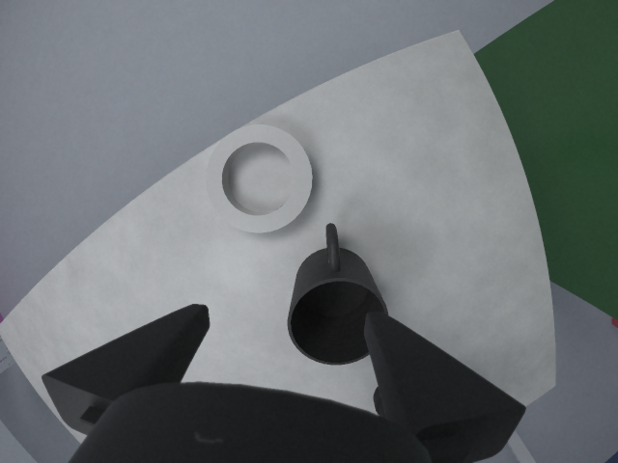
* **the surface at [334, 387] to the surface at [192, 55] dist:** 43 inches.
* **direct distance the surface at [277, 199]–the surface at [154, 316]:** 9 inches.
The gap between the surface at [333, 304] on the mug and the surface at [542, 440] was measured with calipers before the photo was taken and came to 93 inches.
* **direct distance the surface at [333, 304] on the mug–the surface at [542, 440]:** 93 inches.
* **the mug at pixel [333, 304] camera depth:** 13 inches.
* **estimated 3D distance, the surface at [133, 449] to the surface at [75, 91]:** 59 inches.
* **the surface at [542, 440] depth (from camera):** 50 inches.
